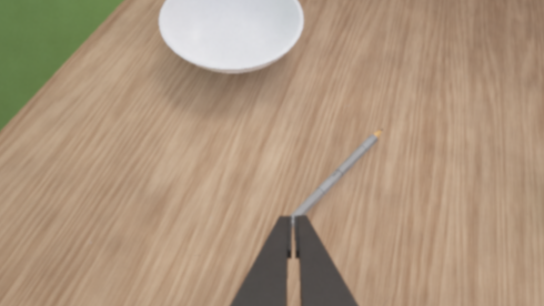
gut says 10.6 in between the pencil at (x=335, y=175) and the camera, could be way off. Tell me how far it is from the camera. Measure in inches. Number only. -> 8.7
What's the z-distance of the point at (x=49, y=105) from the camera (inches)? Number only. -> 10.5
